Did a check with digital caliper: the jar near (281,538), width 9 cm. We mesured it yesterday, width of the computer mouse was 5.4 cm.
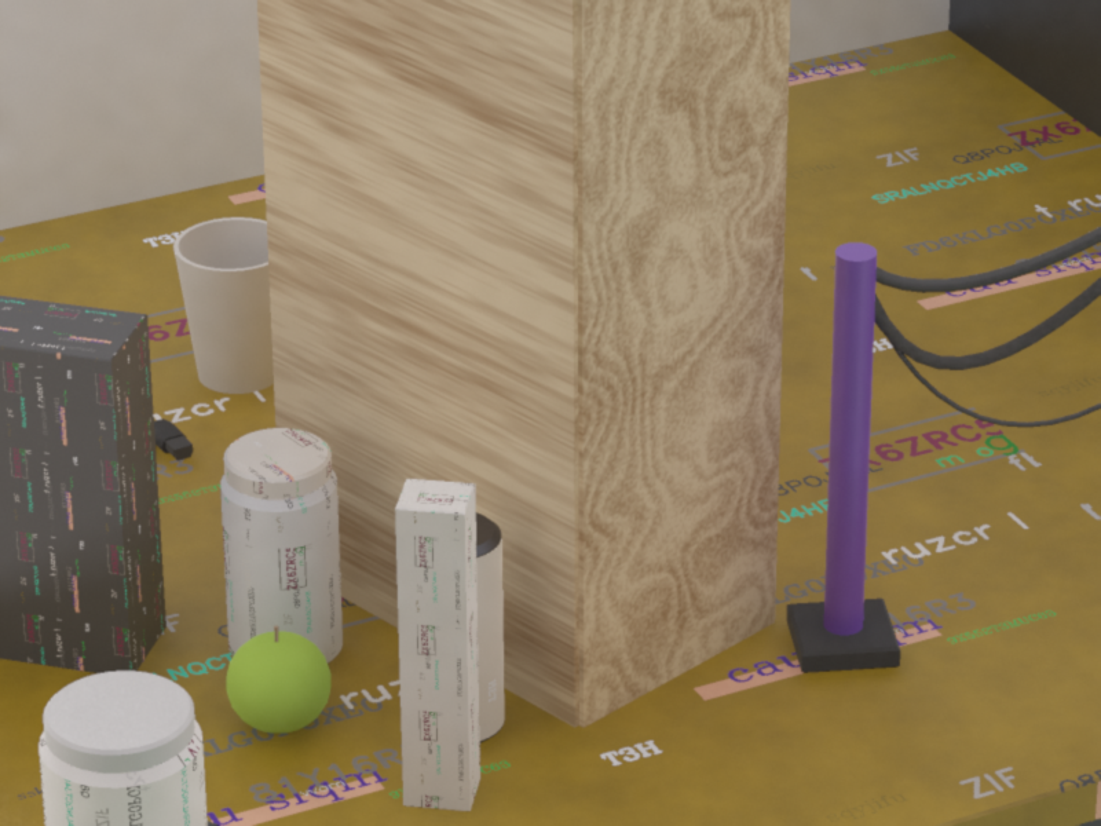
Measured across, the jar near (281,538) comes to 9 cm.
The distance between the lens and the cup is 367 cm.
